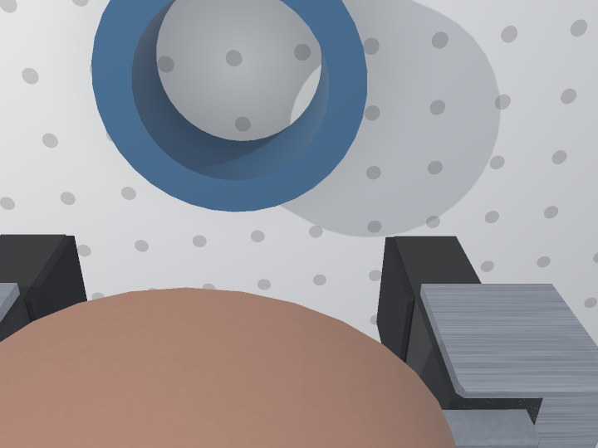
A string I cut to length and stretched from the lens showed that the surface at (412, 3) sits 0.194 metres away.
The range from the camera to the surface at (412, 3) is 0.194 metres.
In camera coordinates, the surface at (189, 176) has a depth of 0.182 metres.
